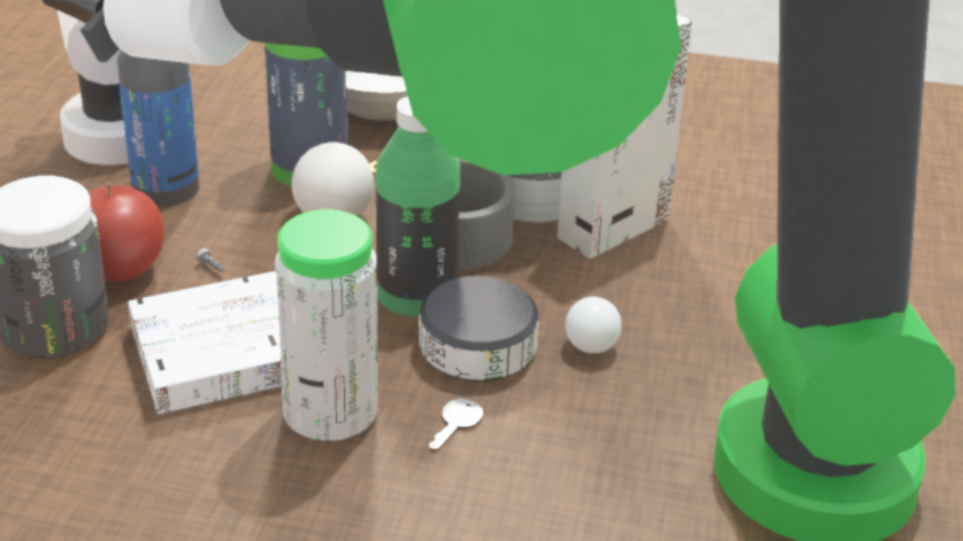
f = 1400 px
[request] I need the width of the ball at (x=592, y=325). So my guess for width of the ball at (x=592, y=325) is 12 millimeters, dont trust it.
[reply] around 39 millimeters
